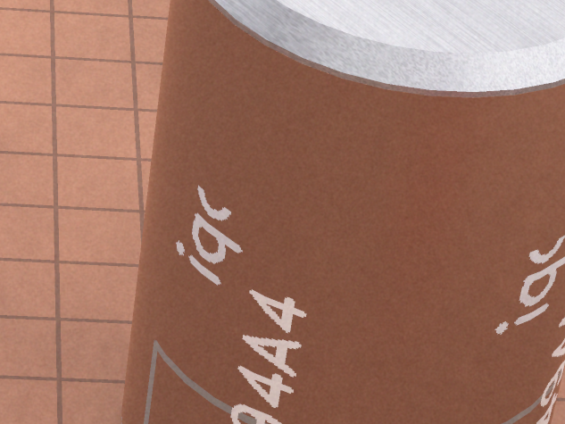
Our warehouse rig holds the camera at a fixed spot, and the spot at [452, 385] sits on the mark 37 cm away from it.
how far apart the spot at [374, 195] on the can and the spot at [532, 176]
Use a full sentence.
Taking depth into account, the spot at [374, 195] on the can and the spot at [532, 176] are 2 cm apart.
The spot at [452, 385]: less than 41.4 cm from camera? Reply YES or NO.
YES
